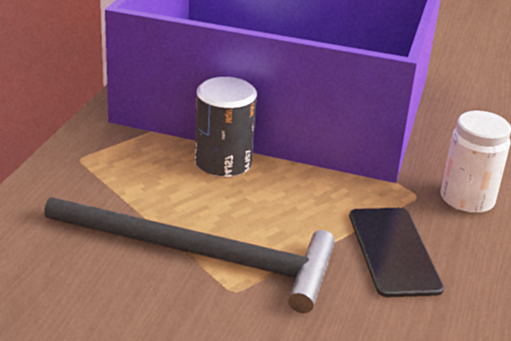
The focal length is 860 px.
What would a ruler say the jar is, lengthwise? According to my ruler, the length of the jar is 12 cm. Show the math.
True size = 12.0 cm (given)
So the length is 12.0 cm.
